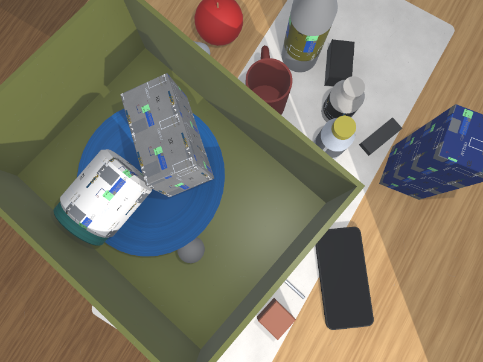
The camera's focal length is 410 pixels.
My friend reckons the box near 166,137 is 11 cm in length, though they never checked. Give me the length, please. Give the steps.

Depth ≈ 54.9 cm
Edge pixels: (146, 82), (183, 191)
Size in pixels = √((183 − 146)² + (191 − 82)²) = 115 px
Real size = depth × size in pixels / focal length = 54.9 × 115 / 410 = 15.4 cm
